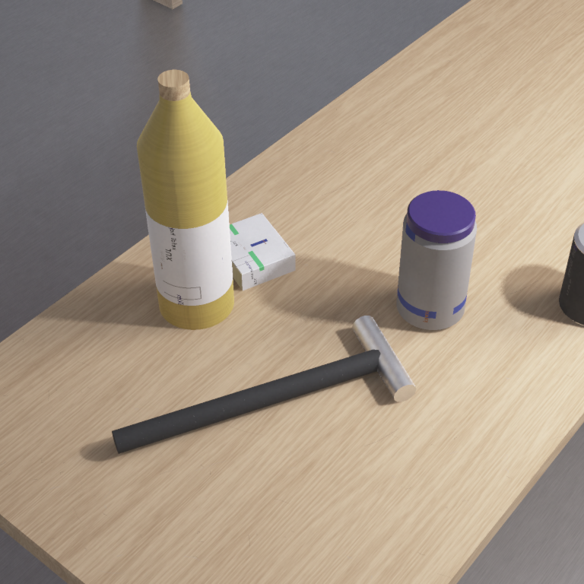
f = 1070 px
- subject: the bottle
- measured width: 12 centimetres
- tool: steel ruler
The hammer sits 159.2 centimetres from the camera.
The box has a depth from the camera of 179.1 centimetres.
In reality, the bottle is 12 centimetres wide.
